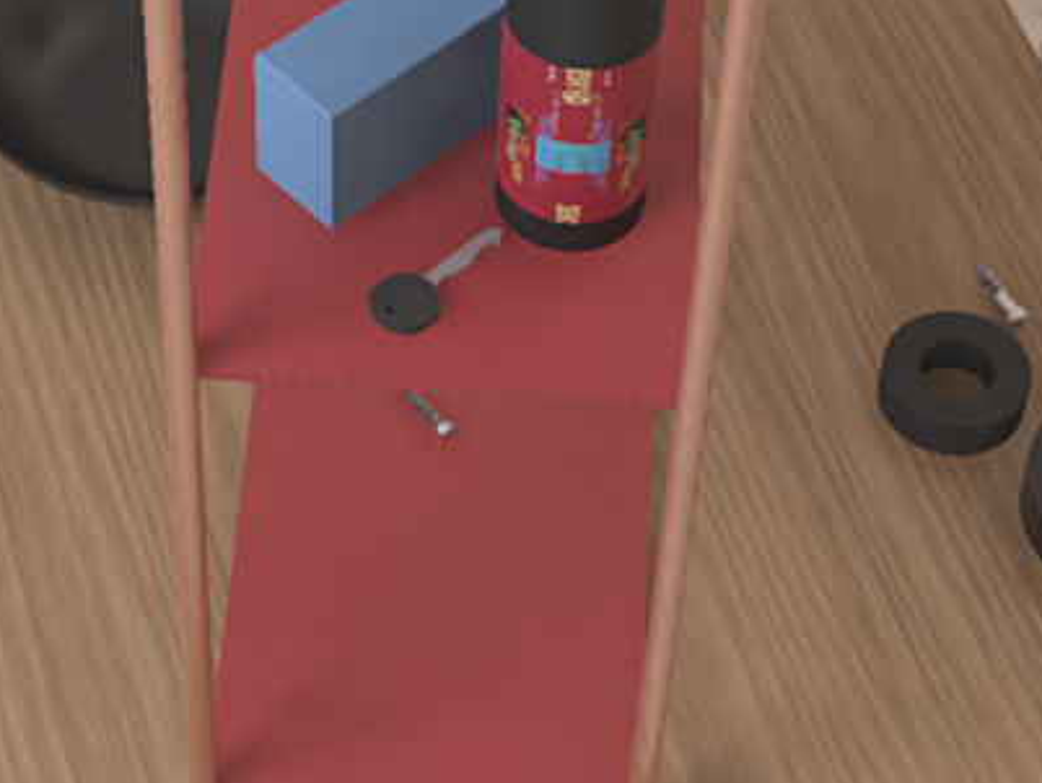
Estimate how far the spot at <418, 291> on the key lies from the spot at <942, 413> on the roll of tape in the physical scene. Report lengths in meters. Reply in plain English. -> ~0.361 m
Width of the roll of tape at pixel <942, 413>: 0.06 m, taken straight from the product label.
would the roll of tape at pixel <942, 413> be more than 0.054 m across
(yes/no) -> yes
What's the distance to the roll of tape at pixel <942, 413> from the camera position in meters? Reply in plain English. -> The depth is 1.45 m.
